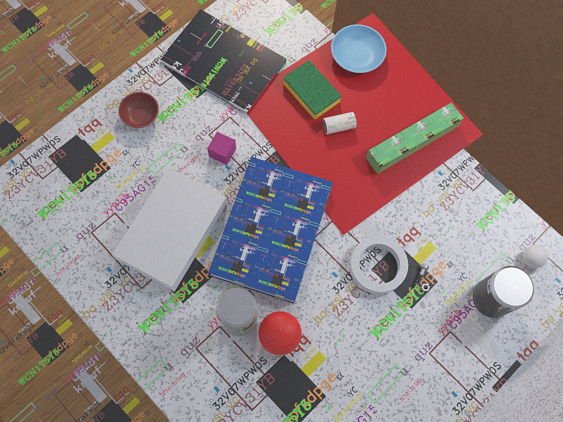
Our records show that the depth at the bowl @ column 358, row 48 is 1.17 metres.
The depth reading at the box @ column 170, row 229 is 1.02 metres.
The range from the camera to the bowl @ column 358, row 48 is 1.17 metres.
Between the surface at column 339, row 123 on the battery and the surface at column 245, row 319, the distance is 0.39 metres.
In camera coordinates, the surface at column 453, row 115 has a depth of 1.1 metres.
